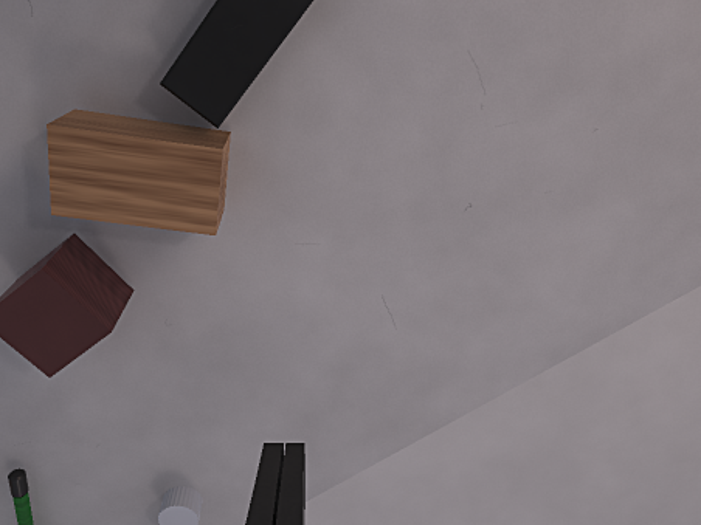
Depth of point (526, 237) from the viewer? 26.3 centimetres
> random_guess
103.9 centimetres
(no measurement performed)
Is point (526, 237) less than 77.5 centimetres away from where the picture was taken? yes
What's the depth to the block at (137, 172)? 20.8 centimetres
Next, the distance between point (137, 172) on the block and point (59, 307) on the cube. 6.2 centimetres
